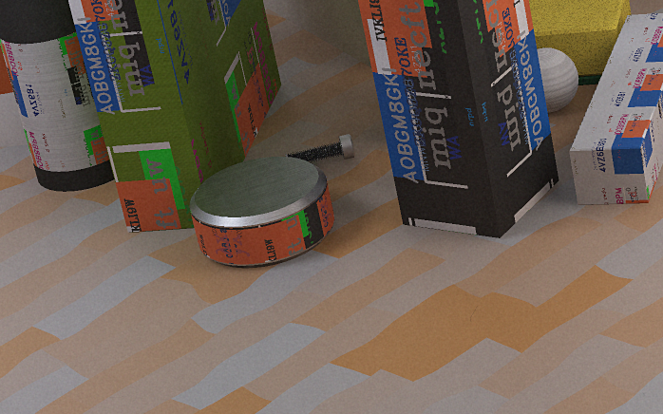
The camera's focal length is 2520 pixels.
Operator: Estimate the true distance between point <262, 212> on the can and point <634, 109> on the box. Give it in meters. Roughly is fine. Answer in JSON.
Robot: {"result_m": 0.2}
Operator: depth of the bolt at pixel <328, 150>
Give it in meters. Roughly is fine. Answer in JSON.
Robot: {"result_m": 1.6}
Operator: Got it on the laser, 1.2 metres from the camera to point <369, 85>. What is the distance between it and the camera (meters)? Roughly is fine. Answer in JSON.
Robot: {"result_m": 1.2}
